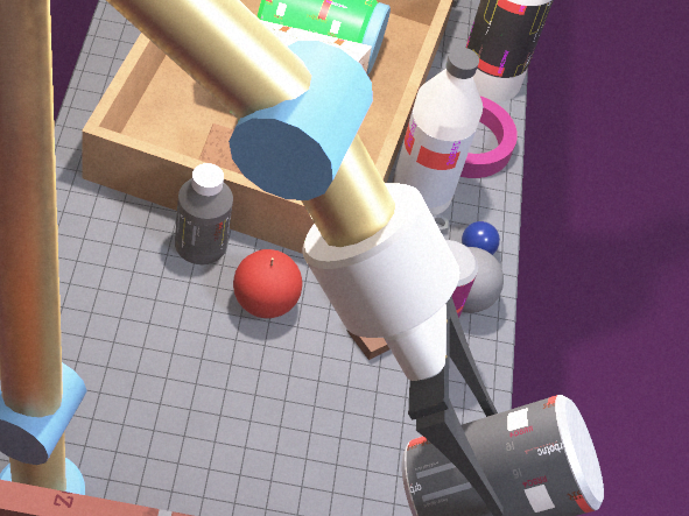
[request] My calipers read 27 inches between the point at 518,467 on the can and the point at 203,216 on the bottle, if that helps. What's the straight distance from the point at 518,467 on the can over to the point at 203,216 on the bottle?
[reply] Straight line: 27 inches.
